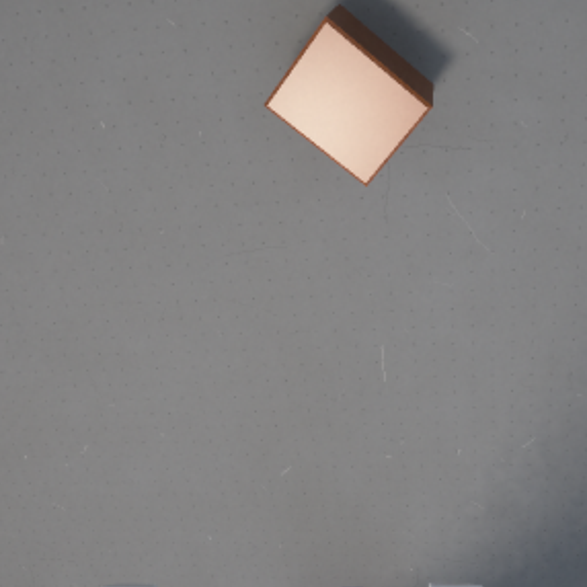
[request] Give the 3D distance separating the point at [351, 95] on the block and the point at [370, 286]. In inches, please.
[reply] They're about 4.4 inches apart.
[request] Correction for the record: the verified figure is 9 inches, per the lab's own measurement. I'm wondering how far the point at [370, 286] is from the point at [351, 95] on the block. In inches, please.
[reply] According to the information above, 9 inches.
